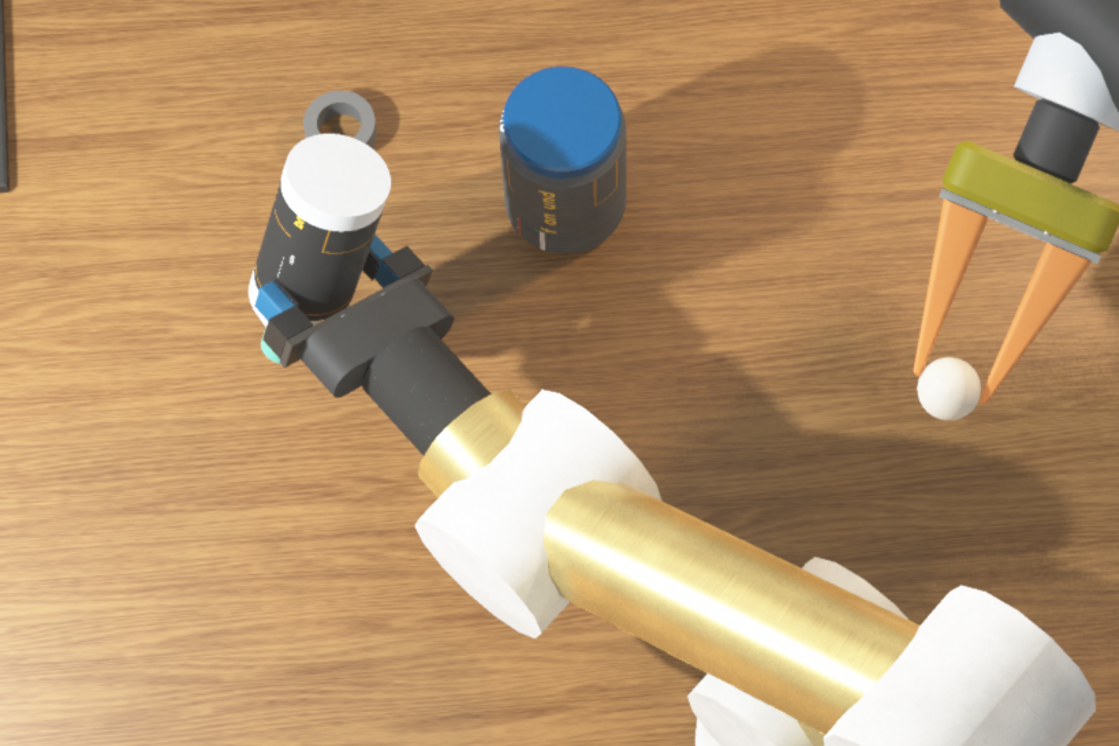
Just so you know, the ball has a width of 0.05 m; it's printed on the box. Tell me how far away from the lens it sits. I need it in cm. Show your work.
True size = 5.0 cm (as stated)
Edge pixels: (918, 388), (980, 388)
Size in pixels = 980 - 918 = 62 px
Focal length ≈ 2880 px
Depth = focal length × true size / size in pixels = 2880 × 5.0 / 62 = 232.3 cm
